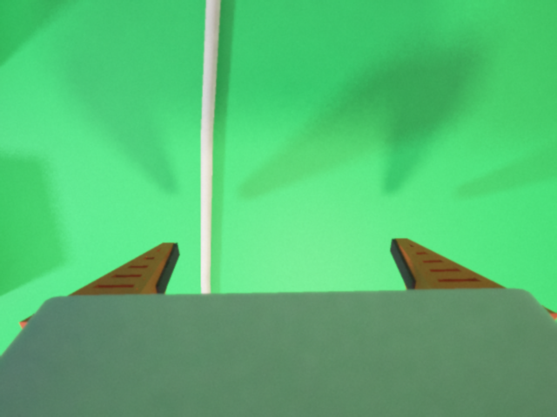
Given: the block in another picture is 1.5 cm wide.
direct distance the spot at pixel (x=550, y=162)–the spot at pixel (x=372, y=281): 8.4 cm
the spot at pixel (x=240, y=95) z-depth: 12.5 cm
